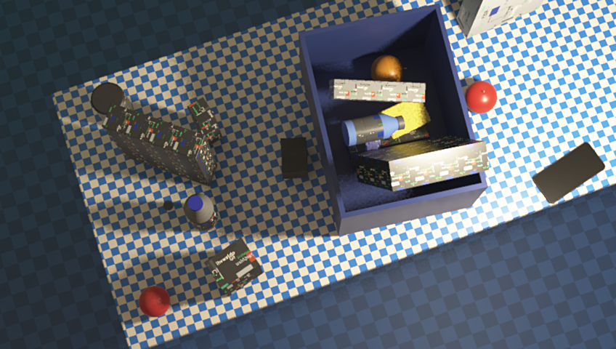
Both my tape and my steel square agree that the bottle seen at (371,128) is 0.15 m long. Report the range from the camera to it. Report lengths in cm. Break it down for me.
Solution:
Actual span = 15.0 cm, as given
Edges: (343, 134), (403, 122)
Span in pixels = sqrt((403 - 343)^2 + (134 - 122)^2) = 61 px
Focal length ≈ 970 px
Distance from the camera = focal length * actual span / span in pixels = 970 * 15.0 / 61 = 238.5 cm
